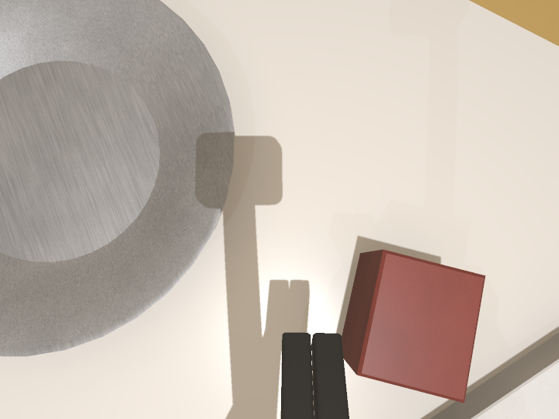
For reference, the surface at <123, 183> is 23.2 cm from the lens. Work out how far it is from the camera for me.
23.2 cm
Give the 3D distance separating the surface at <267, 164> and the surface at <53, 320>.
14.9 cm
